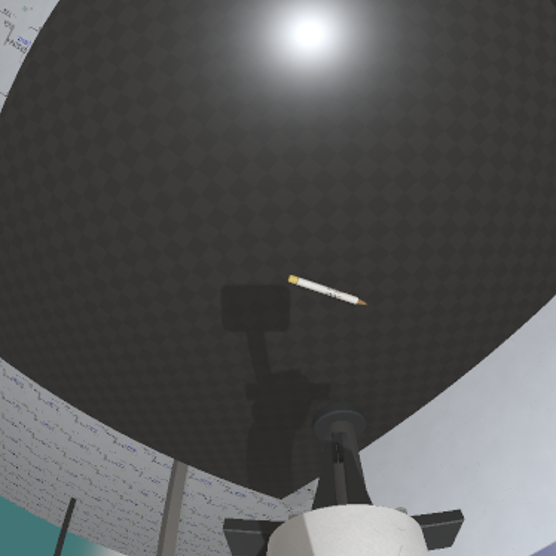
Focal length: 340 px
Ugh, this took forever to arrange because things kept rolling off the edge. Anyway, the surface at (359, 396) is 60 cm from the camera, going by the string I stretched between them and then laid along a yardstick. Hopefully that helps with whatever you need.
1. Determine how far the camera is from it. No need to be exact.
60 cm.
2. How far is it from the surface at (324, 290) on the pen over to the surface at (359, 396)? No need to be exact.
25 cm.
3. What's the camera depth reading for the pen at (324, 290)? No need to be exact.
49 cm.
